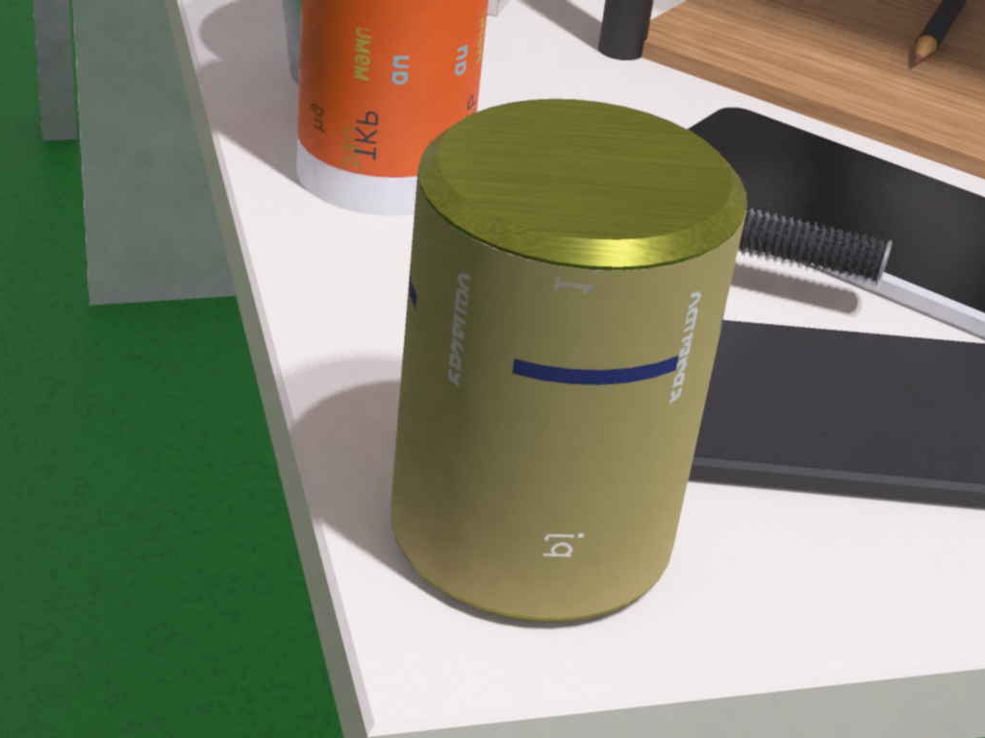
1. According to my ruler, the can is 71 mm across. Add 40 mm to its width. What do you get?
It works out to 111 mm.
